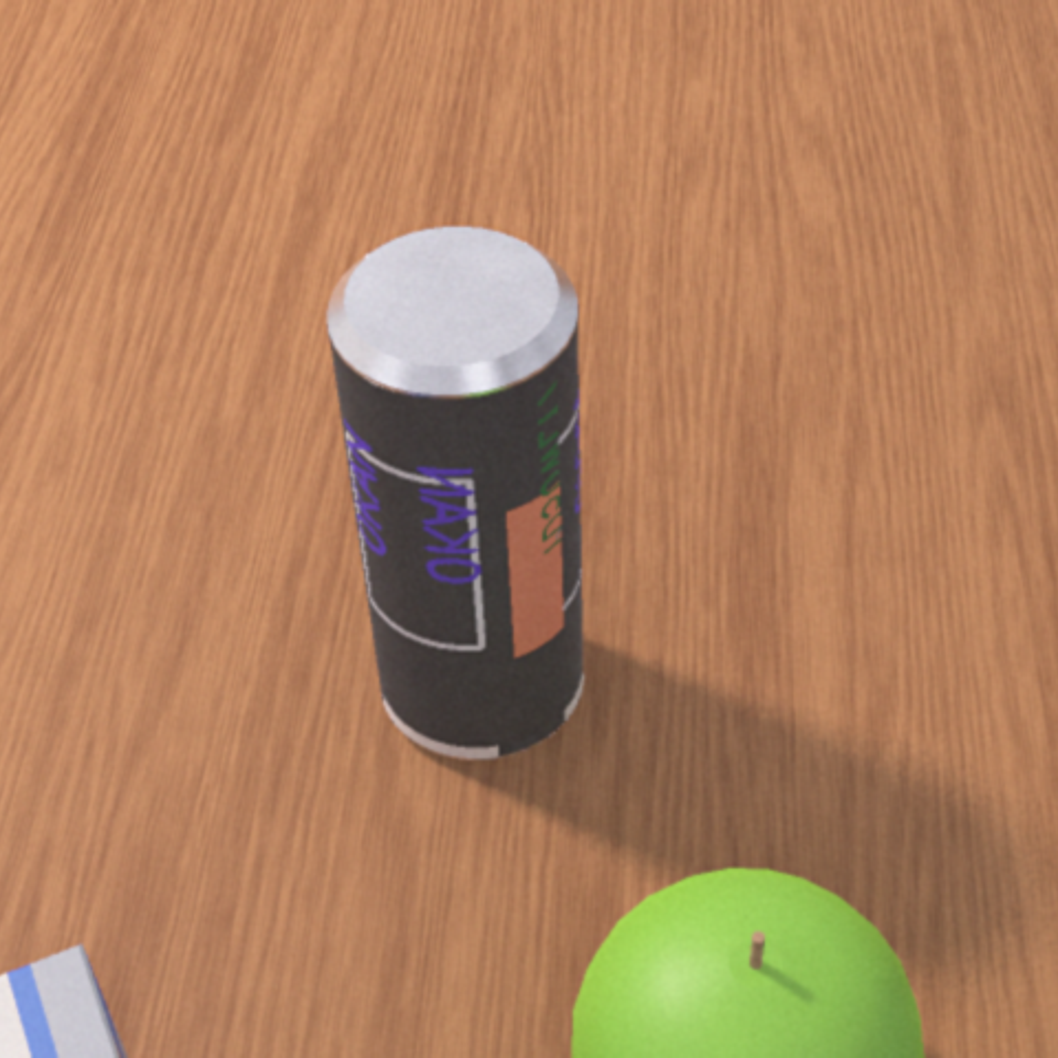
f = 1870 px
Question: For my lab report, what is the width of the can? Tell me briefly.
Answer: It measures about 5.1 centimetres.

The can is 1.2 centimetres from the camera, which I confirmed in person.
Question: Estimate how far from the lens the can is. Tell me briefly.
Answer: I think there's been a mix-up: it looks like 39.7 centimetres, not 1.2 centimetres.

